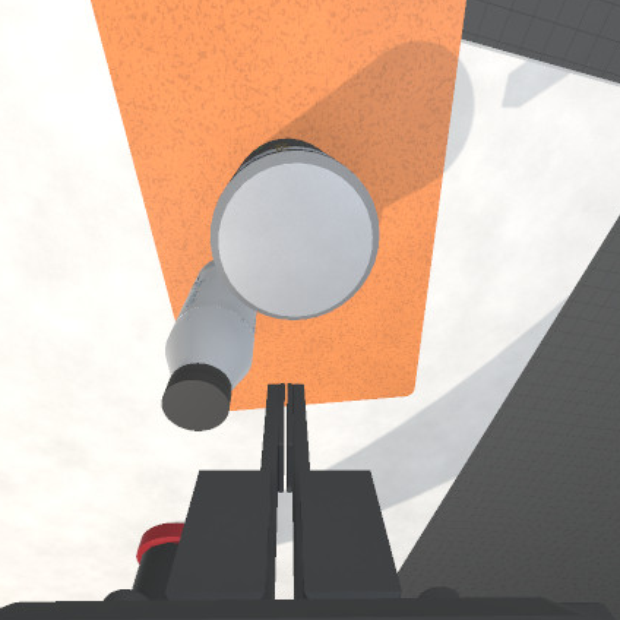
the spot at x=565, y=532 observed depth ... 170.2 centimetres
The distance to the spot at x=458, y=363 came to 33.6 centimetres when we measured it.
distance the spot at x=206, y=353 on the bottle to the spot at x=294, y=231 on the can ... 7 centimetres
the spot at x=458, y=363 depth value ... 33.6 centimetres
